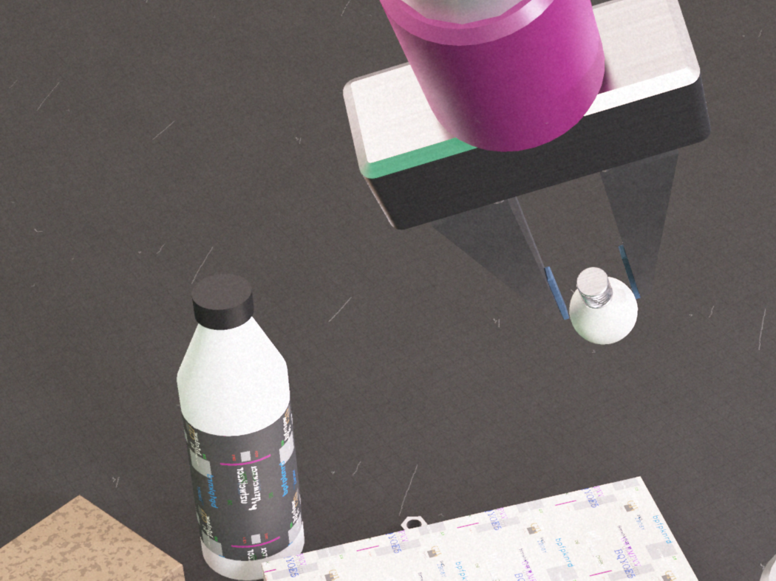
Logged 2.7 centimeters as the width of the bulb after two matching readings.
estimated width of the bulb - 2.7 centimeters
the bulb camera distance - 70.8 centimeters
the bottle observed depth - 100.3 centimeters
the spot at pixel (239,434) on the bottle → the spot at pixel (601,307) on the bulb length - 35.6 centimeters
